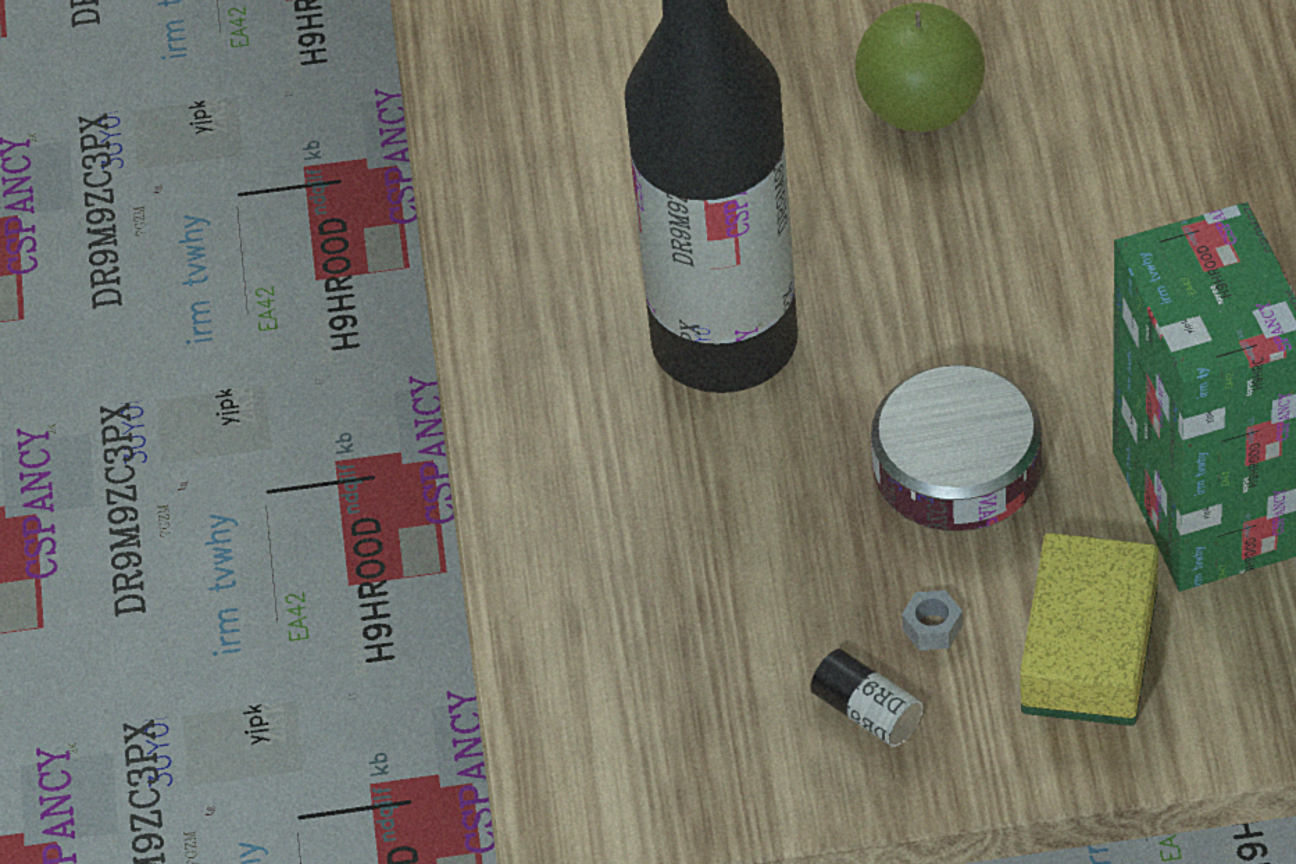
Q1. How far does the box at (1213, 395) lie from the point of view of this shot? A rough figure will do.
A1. 242 cm.

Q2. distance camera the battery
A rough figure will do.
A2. 248 cm.

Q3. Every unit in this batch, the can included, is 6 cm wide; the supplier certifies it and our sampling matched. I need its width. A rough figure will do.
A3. 6 cm.

